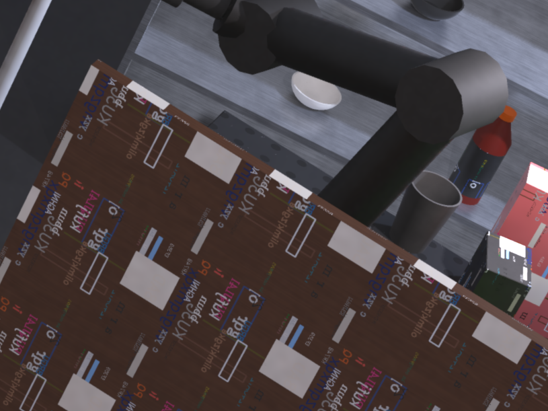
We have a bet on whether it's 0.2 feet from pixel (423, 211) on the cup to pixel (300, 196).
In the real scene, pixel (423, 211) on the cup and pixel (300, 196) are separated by 3 feet, point to point.
